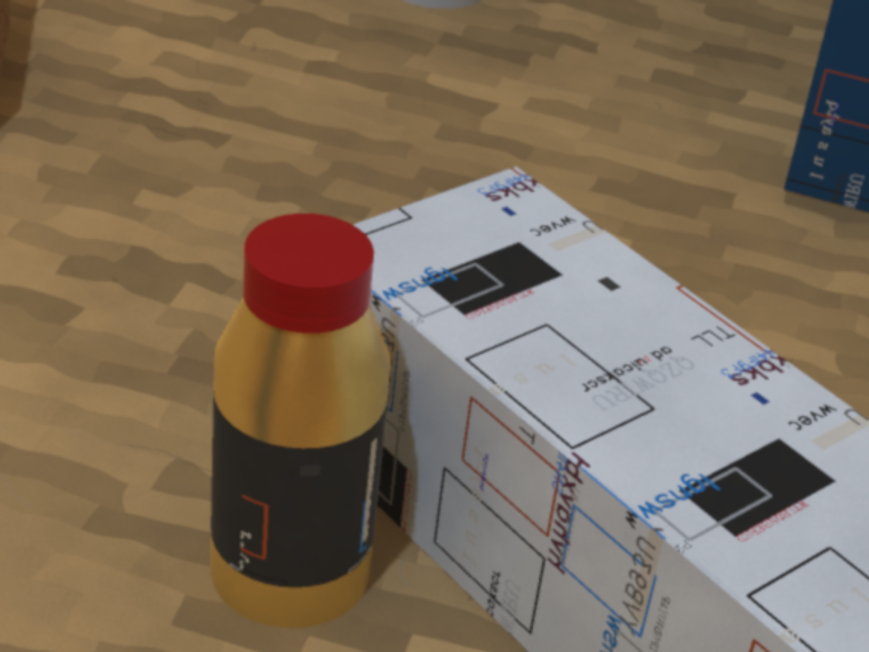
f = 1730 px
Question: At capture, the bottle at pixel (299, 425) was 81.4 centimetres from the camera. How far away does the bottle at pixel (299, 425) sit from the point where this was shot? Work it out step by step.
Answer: Depth ≈ 81.4 cm (as stated)
There's nothing to calculate: the depth is 81.4 cm.
